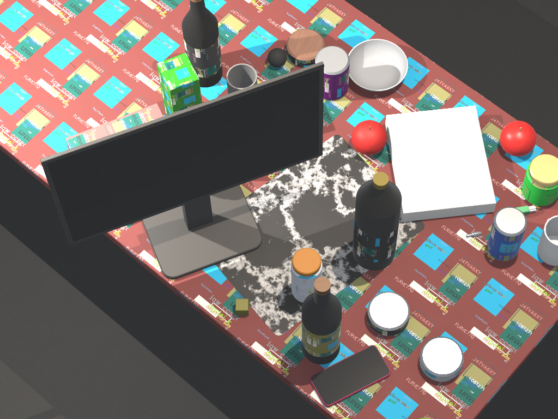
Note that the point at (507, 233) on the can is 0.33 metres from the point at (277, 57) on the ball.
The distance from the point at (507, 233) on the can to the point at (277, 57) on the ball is 0.33 metres.
